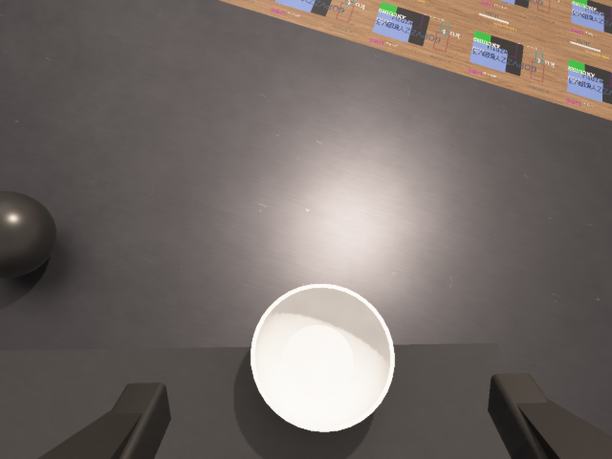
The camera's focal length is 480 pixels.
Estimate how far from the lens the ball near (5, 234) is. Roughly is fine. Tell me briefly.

Approximately 34 centimeters.

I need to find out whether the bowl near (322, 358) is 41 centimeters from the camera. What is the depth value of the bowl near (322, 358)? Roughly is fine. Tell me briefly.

Roughly 39 centimeters.

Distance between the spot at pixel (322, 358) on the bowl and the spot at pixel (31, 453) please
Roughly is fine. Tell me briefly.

Estimated: 22 centimeters.

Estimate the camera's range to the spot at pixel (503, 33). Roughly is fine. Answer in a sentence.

I'd estimate 159 centimeters.

